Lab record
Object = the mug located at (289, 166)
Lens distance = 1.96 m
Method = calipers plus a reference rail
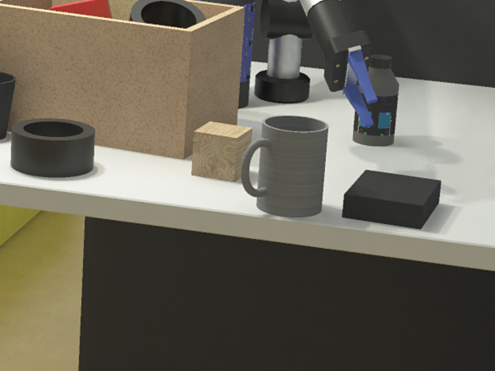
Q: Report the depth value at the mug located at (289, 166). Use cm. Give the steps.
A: Depth = 196.0 cm (from the question)
There's nothing to calculate: the depth is 196.0 cm.
